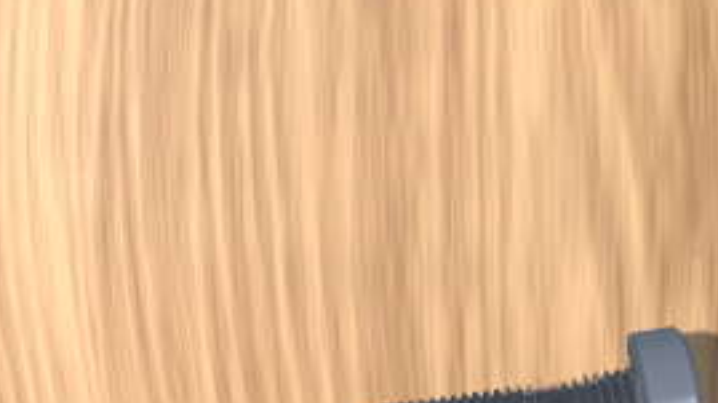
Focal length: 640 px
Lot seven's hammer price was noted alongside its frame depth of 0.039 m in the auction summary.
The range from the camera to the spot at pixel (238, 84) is 0.125 m.
